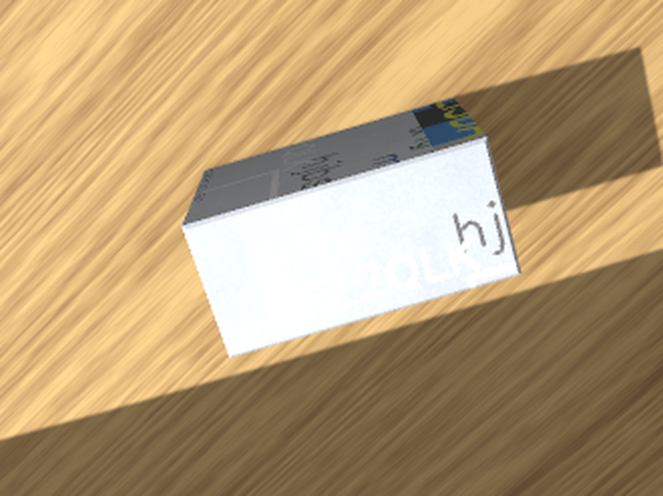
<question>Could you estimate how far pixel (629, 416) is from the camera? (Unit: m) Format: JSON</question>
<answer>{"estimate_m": 0.253}</answer>
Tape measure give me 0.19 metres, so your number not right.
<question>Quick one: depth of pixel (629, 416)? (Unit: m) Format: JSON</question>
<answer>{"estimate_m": 0.19}</answer>
